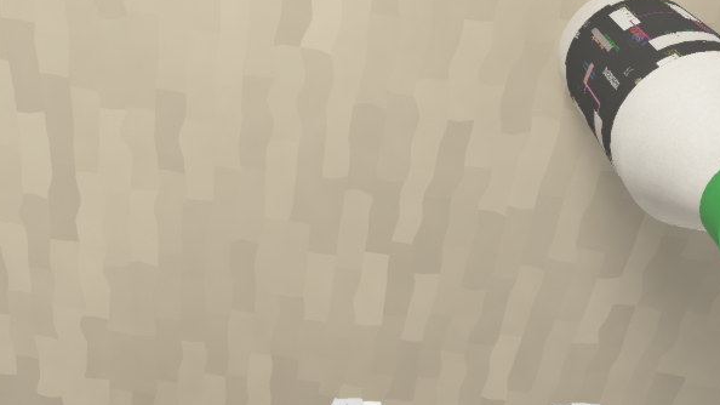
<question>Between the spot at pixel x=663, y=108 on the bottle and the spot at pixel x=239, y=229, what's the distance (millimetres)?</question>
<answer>210 mm.</answer>
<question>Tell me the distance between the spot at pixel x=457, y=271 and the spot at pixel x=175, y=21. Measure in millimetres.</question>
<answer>176 mm.</answer>
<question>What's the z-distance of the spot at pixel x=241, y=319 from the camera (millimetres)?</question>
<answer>388 mm.</answer>
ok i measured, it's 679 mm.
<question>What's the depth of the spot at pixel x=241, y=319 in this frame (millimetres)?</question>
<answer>679 mm.</answer>
